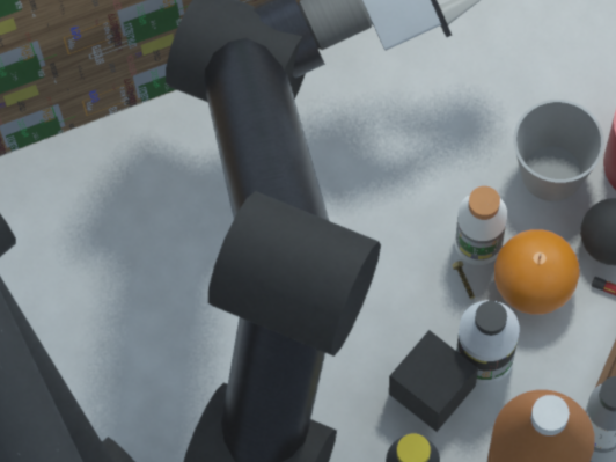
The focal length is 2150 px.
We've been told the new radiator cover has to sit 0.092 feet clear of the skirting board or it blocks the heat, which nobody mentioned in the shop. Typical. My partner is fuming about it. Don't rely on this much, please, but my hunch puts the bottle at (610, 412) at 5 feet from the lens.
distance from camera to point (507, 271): 7 feet
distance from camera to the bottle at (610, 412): 6 feet
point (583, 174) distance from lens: 7 feet
